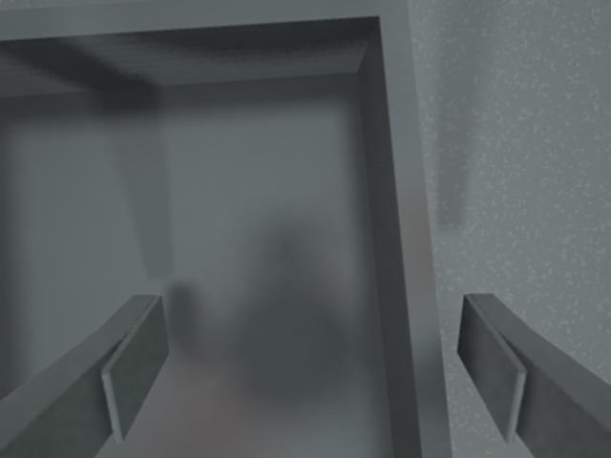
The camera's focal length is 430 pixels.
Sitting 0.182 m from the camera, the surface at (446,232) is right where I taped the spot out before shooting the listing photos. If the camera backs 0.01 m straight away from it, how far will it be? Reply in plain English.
Going by the figure you gave, it's 0.192 m.

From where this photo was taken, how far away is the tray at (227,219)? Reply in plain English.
Seen from the camera, the tray at (227,219) lies at a depth of 0.175 m.

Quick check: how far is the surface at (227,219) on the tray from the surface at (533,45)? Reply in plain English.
The vector from the surface at (227,219) on the tray to the surface at (533,45) has a length of 0.153 m.

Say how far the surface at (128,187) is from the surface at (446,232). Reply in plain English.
The distance from the surface at (128,187) to the surface at (446,232) is 0.134 m.

